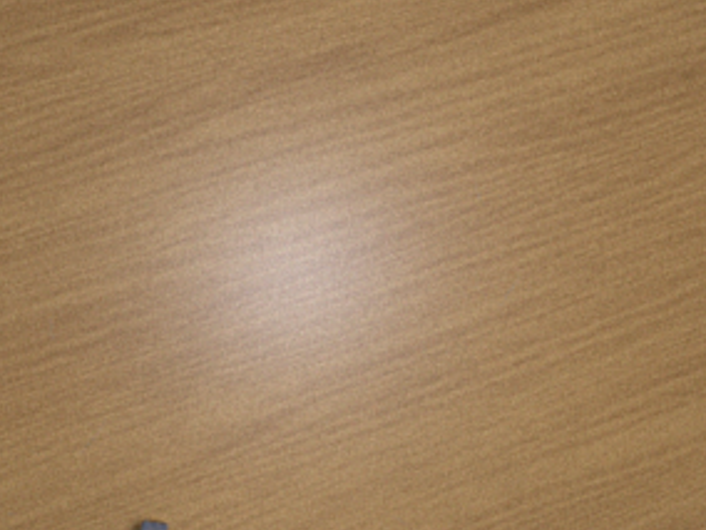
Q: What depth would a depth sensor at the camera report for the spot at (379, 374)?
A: 275 mm.
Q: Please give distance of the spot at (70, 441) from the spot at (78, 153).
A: 96 mm.
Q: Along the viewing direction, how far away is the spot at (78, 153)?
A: 253 mm.
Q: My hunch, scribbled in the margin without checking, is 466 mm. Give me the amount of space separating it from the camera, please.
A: 253 mm.
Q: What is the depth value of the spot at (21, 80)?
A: 251 mm.
